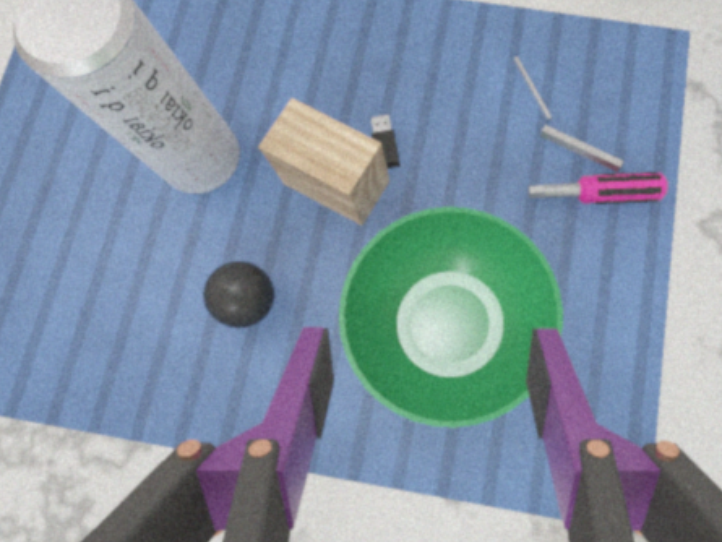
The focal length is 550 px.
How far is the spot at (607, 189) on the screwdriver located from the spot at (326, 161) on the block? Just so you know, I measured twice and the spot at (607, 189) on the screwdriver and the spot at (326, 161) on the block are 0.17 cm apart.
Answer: 0.17 cm can't be right. It looks like about 0.17 m.
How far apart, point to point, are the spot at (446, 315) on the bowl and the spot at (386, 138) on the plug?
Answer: 0.123 m
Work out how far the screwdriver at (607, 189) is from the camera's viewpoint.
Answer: 0.324 m
